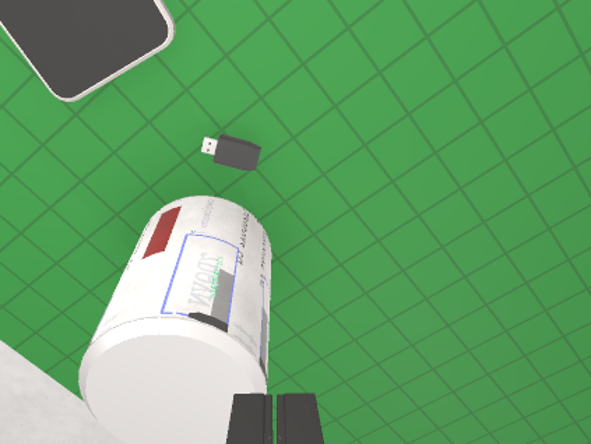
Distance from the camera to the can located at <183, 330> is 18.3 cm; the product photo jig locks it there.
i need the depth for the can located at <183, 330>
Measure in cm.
18.3 cm.
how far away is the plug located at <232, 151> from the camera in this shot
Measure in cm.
25.7 cm.
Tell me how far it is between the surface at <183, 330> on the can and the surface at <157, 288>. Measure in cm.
2.5 cm.
